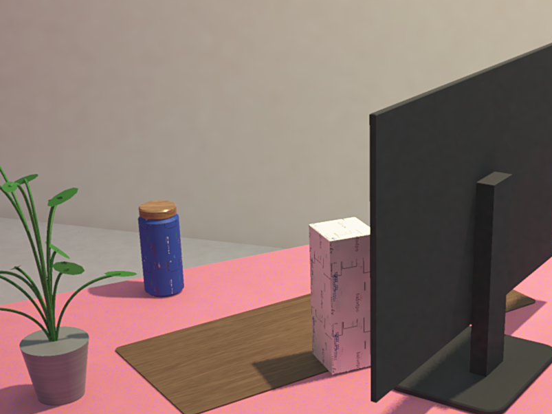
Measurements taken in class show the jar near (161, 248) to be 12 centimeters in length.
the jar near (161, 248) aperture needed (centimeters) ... 5
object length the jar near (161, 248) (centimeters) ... 12
